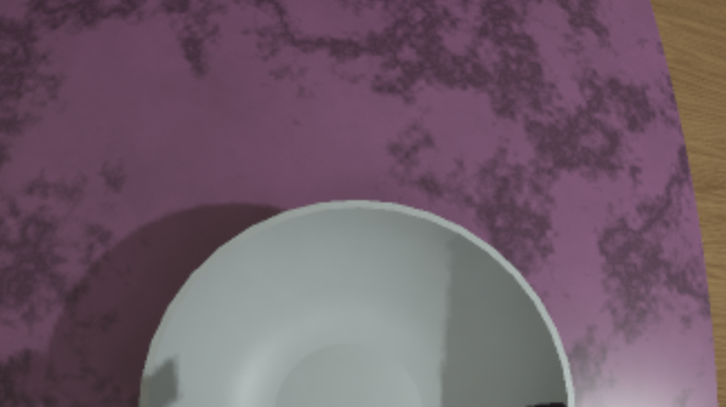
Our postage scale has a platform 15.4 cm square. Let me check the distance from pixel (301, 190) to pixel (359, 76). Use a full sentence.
From pixel (301, 190) to pixel (359, 76) it is 7.2 cm.
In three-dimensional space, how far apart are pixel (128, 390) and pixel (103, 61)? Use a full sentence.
The segment joining pixel (128, 390) and pixel (103, 61) has a length of 16.7 cm.
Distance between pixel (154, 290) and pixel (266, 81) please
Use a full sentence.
The segment joining pixel (154, 290) and pixel (266, 81) has a length of 11.9 cm.
